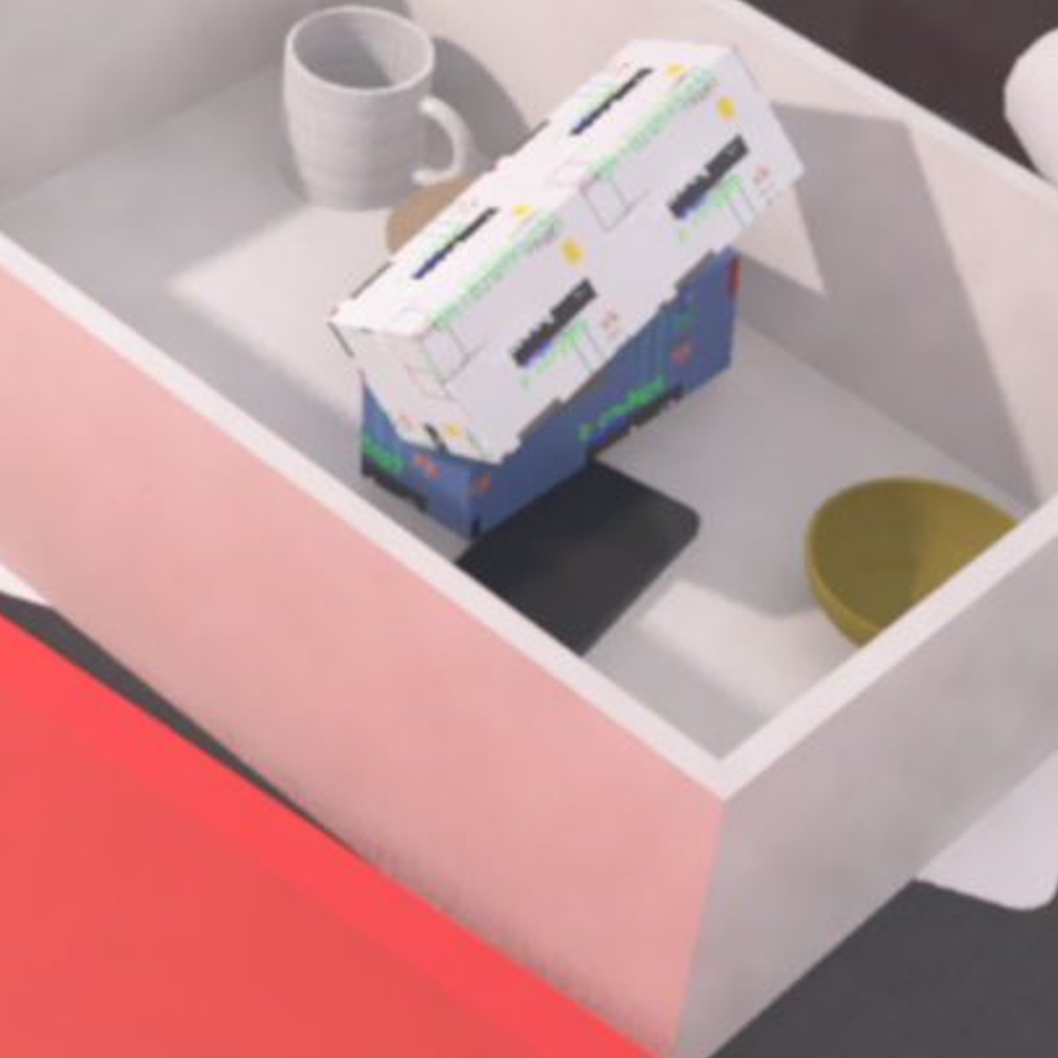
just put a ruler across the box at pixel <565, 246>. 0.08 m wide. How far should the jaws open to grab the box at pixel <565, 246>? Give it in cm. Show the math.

Real size = 8.0 cm (given)
So the width is 8.0 cm.
